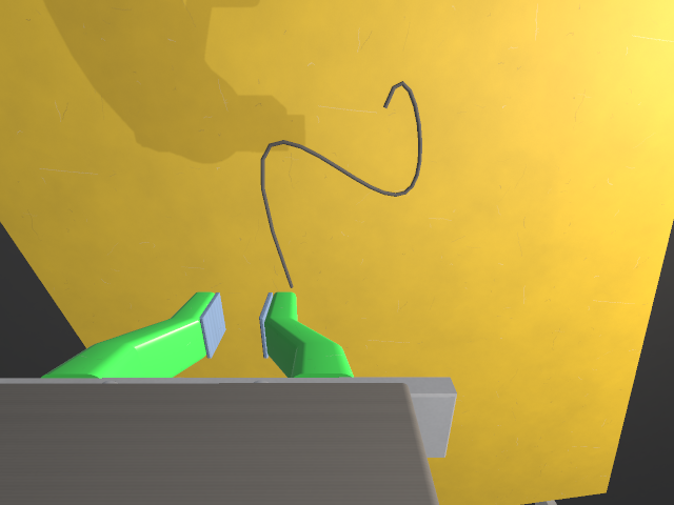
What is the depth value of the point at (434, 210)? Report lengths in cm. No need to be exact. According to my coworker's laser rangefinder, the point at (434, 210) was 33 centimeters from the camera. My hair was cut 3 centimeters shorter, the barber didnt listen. 33
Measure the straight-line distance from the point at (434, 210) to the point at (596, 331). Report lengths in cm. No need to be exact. 27
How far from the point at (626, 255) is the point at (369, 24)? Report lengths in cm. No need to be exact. 35
